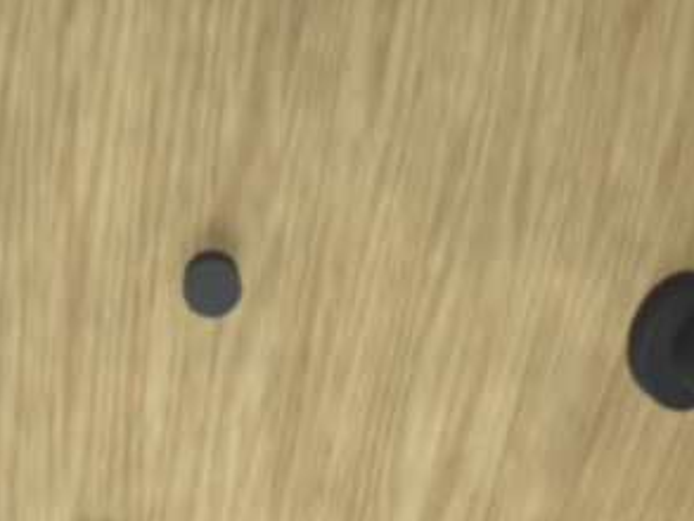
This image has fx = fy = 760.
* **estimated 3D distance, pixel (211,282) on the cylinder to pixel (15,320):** 115 millimeters.
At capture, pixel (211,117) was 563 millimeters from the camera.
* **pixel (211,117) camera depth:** 563 millimeters.
